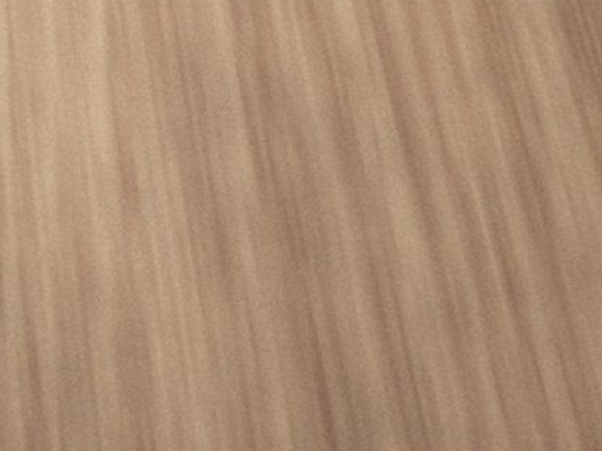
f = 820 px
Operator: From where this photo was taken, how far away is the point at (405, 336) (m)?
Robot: 0.172 metres
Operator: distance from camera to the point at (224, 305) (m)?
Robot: 0.172 metres
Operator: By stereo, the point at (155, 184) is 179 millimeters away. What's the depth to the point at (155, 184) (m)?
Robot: 0.179 metres
